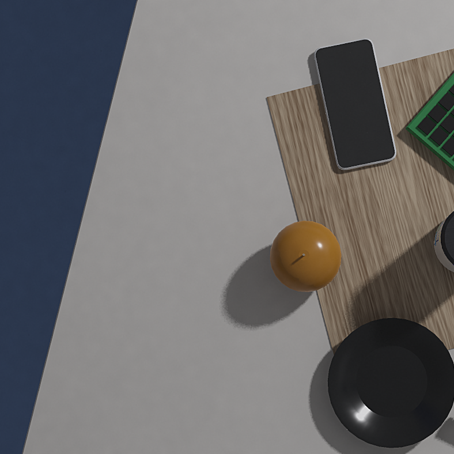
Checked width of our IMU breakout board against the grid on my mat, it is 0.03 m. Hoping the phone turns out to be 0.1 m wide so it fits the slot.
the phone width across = 0.07 m
